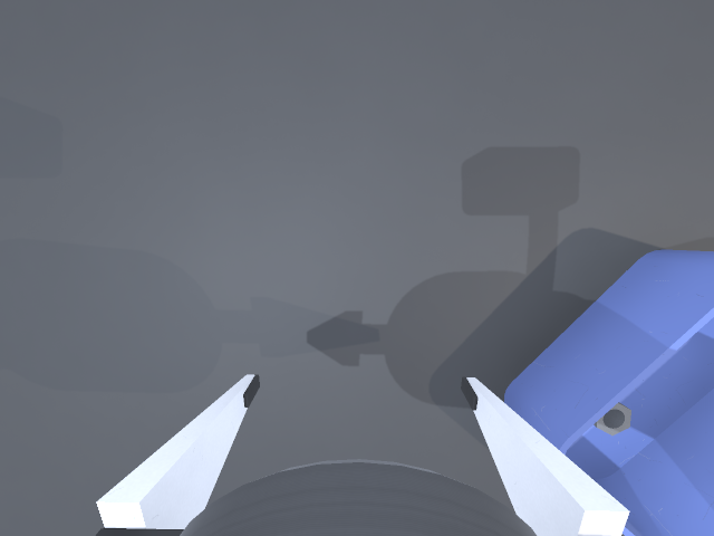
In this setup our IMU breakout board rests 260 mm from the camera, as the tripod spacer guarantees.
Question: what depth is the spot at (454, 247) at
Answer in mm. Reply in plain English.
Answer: In camera coordinates, the spot at (454, 247) has a depth of 160 mm.

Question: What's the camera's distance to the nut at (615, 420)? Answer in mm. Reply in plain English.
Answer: The nut at (615, 420) is at a depth of 160 mm.

